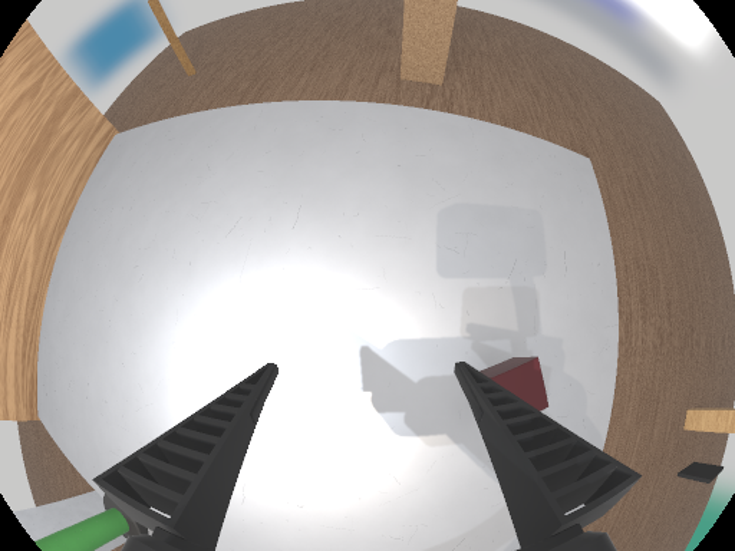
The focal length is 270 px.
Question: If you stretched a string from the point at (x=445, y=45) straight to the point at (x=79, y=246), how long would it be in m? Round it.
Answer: About 1.97 m

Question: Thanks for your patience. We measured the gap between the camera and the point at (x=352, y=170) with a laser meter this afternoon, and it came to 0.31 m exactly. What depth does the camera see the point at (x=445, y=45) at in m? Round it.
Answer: About 1.3 m

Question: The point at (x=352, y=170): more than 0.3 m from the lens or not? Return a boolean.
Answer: True

